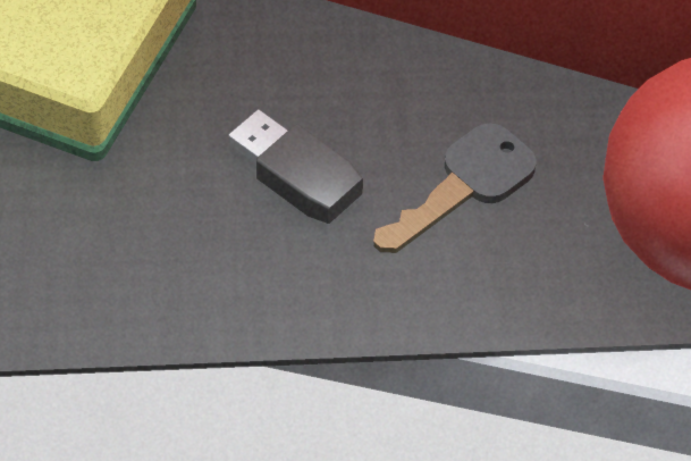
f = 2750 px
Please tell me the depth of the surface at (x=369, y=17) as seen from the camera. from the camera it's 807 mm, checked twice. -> 807 mm
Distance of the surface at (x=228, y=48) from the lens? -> around 799 mm
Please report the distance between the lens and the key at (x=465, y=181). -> around 768 mm
